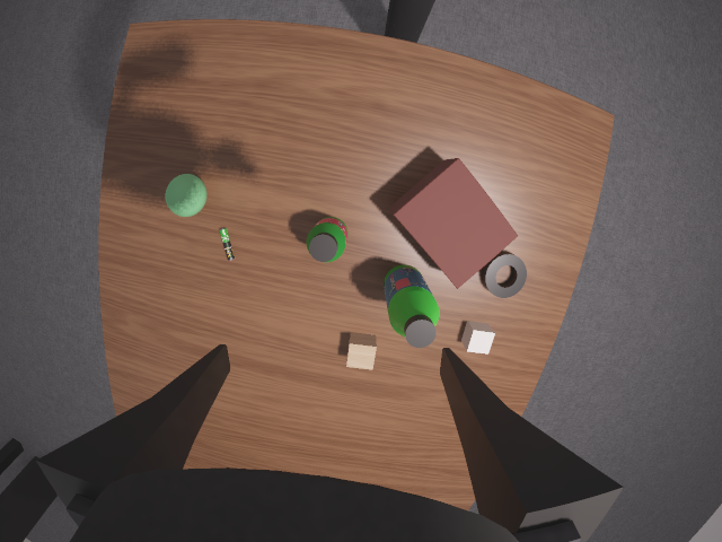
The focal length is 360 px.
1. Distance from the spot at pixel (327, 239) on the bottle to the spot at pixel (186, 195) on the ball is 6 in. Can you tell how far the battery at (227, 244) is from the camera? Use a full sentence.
The camera sees the battery at (227, 244) at a depth of 15 in.
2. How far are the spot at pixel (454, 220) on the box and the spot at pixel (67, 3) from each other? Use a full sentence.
Taking depth into account, the spot at pixel (454, 220) on the box and the spot at pixel (67, 3) are 58 in apart.
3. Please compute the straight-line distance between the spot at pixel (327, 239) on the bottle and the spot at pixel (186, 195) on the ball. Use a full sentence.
Between the spot at pixel (327, 239) on the bottle and the spot at pixel (186, 195) on the ball, the distance is 6 in.
